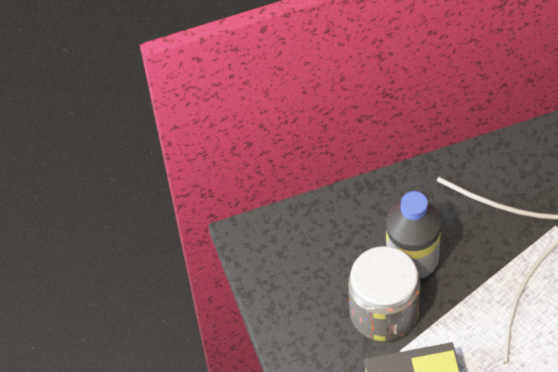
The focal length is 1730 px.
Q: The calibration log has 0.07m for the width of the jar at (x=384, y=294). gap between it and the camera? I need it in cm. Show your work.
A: Real size ≈ 7.0 cm, as given
Edges: (349, 293), (418, 293)
Size in the image = 418 − 349 = 69 px
Depth = focal length × real size ÷ size in the image = 1730 × 7.0 ÷ 69 = 175.5 cm
